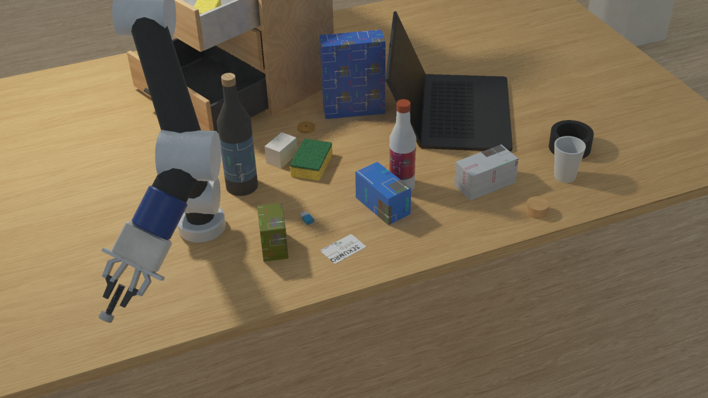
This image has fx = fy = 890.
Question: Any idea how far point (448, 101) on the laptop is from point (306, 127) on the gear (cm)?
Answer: 39 cm.

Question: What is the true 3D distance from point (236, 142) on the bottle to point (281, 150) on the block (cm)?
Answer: 17 cm.

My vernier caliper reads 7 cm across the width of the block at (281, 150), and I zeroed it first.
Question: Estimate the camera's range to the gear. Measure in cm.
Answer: 242 cm.

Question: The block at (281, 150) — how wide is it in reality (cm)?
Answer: 7 cm.

